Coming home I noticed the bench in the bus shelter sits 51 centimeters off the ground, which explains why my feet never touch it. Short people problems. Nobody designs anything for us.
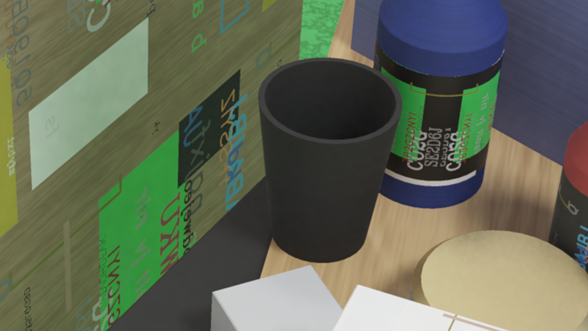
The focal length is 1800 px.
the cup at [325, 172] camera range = 82.9 centimeters.
